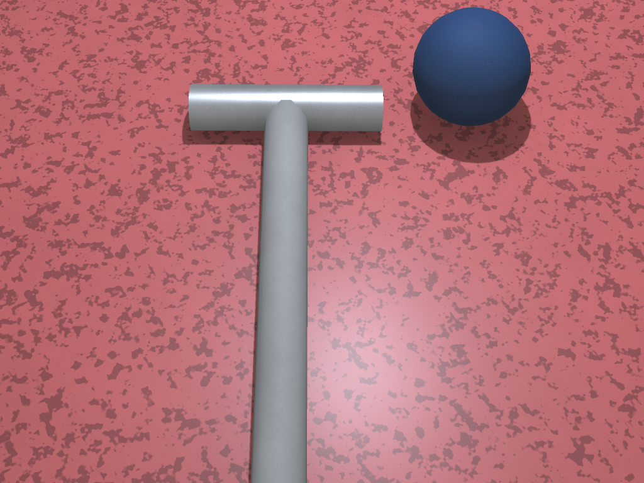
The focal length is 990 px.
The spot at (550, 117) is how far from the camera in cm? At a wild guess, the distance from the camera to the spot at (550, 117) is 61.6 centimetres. That's 58.8 centimetres.
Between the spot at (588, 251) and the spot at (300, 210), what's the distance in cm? 15.7 centimetres or so.
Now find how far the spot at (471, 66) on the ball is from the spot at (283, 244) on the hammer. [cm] Close to 14.2 centimetres.
